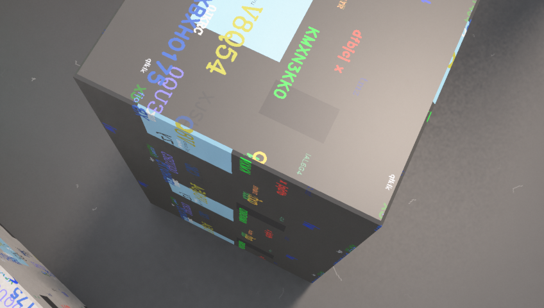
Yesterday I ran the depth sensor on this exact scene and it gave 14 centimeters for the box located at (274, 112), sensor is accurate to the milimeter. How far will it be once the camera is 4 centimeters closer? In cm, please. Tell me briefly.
That would be 10 centimeters.
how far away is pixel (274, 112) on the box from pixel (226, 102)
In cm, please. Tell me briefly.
It comes to 1.1 centimeters.
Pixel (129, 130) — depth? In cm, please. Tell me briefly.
Depth: 16.3 centimeters.
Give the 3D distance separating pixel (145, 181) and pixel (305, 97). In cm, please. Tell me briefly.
It comes to 10.1 centimeters.
